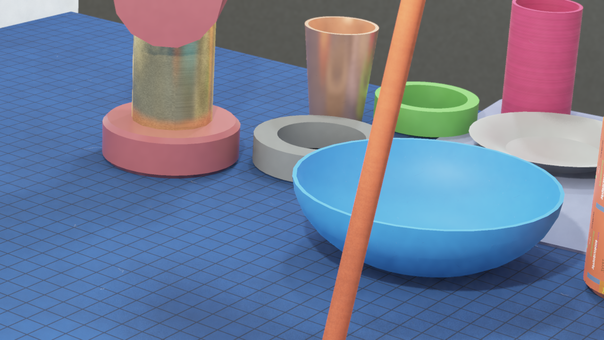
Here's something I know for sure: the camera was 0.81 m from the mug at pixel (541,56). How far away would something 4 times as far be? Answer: Going by the figure you gave, it's 3.24 m.
